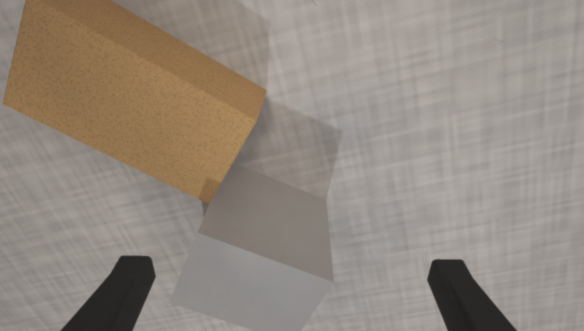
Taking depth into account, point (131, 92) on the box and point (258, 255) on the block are 0.109 metres apart.
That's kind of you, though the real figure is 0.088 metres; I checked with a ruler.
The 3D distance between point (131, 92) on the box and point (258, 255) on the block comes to 0.088 metres.
